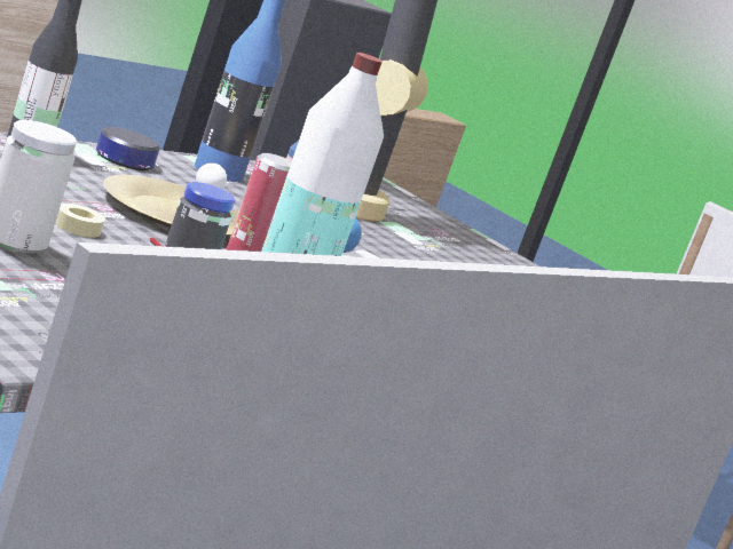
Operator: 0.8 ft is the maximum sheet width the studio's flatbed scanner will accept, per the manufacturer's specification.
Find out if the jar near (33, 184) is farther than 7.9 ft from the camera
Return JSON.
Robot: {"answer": false}
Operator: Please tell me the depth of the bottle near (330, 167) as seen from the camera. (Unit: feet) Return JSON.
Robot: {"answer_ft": 5.7}
